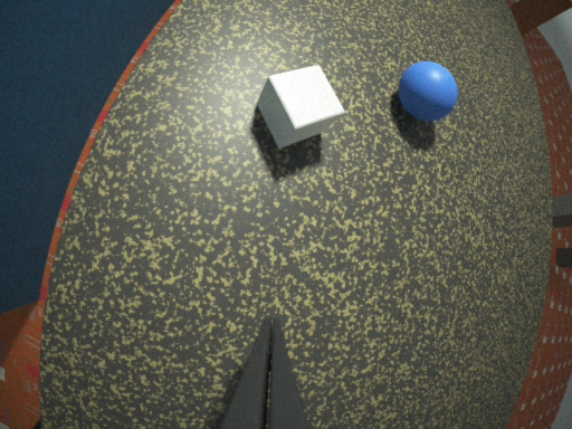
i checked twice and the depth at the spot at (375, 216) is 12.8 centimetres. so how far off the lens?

12.8 centimetres

